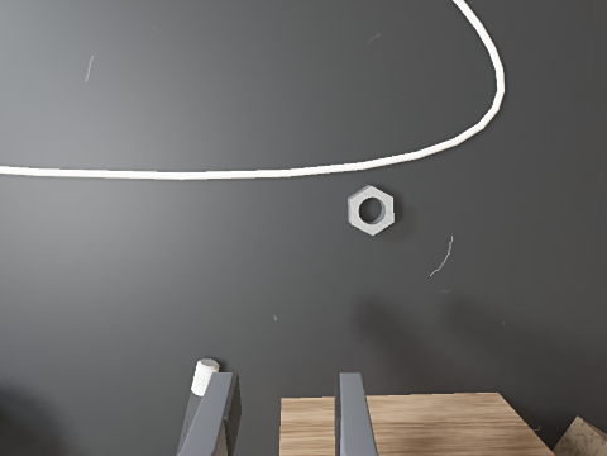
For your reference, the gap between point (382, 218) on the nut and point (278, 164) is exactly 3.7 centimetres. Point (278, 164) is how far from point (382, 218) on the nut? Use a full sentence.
The segment joining point (382, 218) on the nut and point (278, 164) has a length of 3.7 centimetres.

